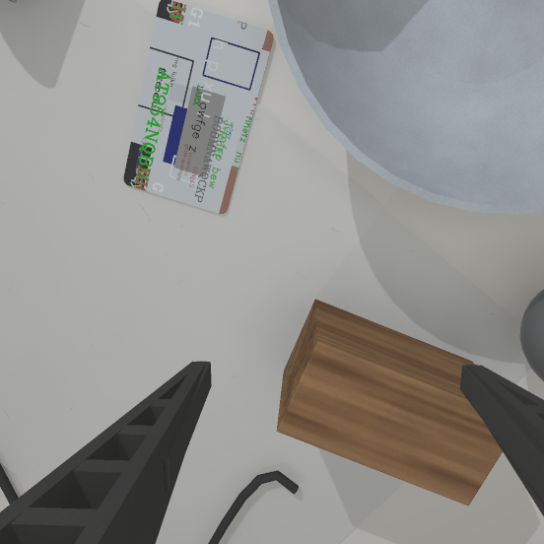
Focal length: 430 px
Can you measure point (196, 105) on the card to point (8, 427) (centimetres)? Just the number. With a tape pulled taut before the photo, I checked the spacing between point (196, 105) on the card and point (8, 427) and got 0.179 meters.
17.9

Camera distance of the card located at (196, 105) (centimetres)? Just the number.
16.9

